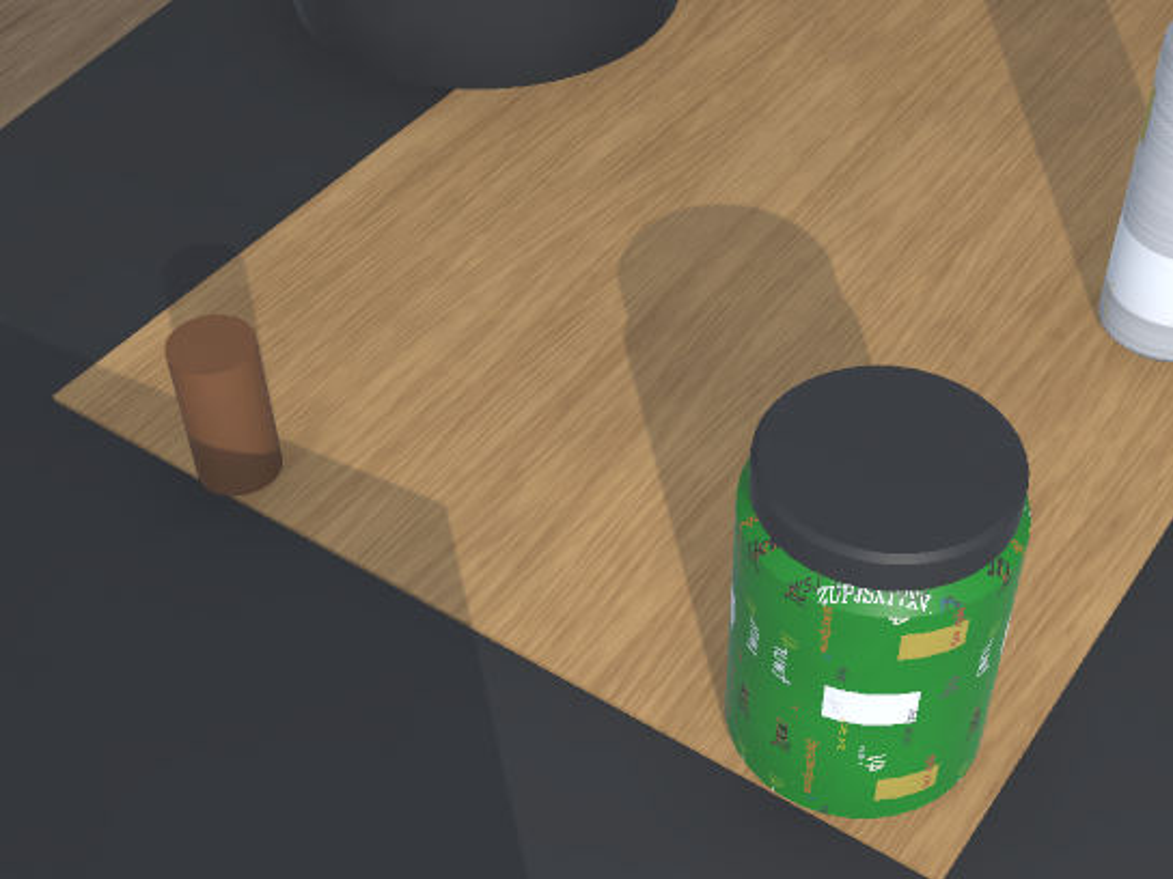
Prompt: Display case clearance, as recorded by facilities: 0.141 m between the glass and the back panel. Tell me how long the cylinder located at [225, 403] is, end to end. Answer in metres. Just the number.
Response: 0.066

